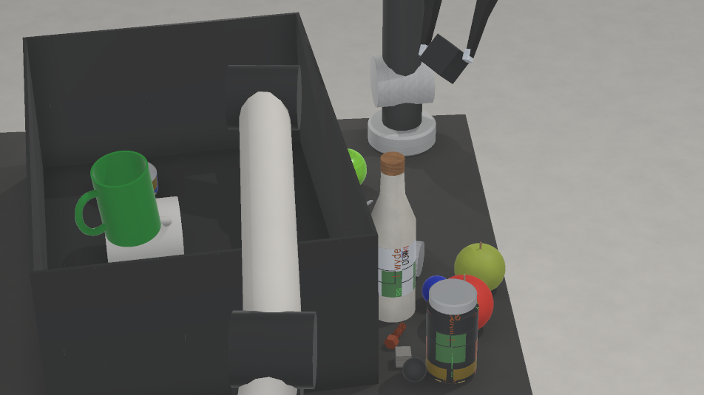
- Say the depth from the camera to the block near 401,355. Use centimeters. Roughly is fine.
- That's 204 cm.
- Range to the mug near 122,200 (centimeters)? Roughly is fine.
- The depth is 207 cm.
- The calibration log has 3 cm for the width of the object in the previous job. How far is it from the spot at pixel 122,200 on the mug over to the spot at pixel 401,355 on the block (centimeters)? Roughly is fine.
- The distance is about 40 cm.
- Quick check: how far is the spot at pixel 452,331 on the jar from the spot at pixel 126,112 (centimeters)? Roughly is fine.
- About 71 cm.
